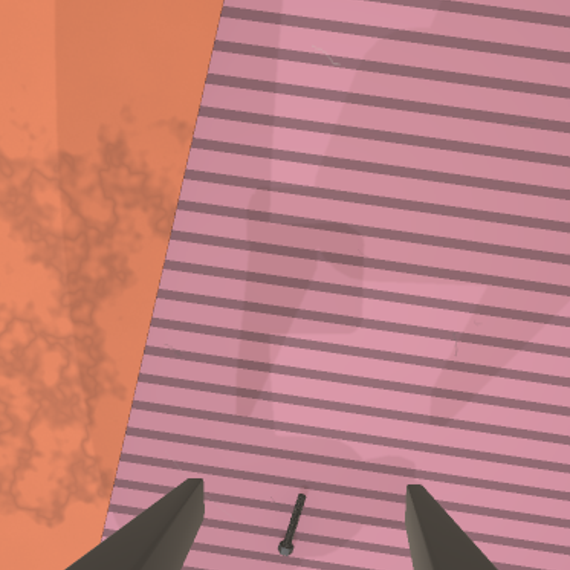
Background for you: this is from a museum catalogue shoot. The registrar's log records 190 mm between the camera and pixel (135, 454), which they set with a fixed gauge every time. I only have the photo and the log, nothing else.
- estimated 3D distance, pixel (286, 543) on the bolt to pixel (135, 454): 62 mm
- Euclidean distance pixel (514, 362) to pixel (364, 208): 71 mm
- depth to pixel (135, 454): 190 mm
